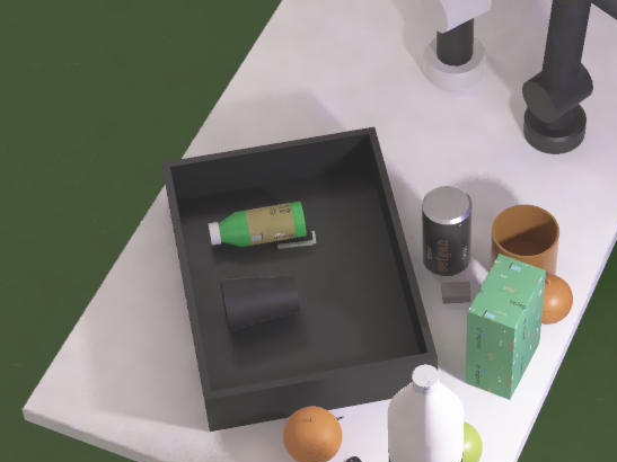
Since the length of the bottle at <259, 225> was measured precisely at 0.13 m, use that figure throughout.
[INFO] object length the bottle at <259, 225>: 0.13 m
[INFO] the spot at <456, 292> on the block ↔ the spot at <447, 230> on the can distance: 0.1 m
